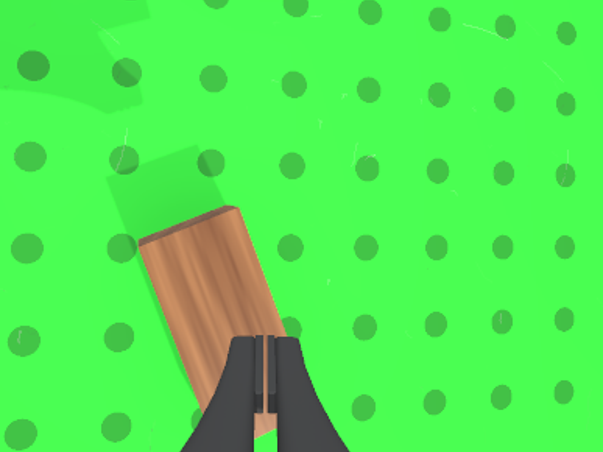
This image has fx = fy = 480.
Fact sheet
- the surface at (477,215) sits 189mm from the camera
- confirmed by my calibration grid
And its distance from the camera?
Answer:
The camera is 189mm from the surface at (477,215).
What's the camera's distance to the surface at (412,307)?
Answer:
Depth: 183mm.
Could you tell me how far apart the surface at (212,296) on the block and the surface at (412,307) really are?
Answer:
I get 79mm.
